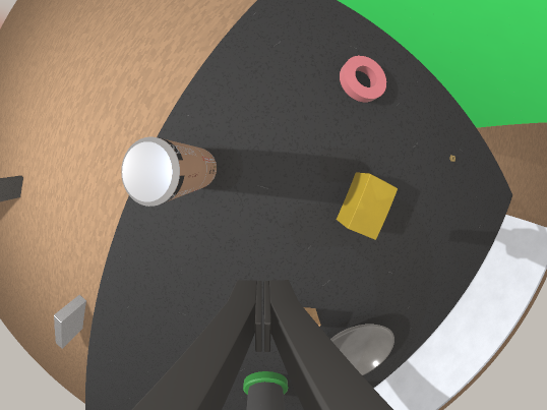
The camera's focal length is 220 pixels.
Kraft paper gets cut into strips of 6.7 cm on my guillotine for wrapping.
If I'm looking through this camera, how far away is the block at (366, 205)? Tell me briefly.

The z-distance from the camera to the block at (366, 205) is 24.4 cm.

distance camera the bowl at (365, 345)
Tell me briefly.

Relative to the camera, the bowl at (365, 345) sits at a depth of 33.6 cm.

